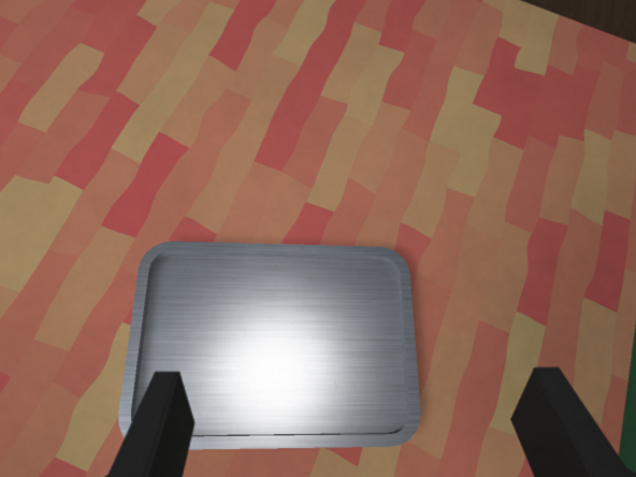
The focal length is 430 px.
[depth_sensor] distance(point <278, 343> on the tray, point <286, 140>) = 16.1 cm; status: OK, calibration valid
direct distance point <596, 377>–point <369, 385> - 16.7 cm
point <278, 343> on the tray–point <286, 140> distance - 16.1 cm
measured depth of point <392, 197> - 33.9 cm
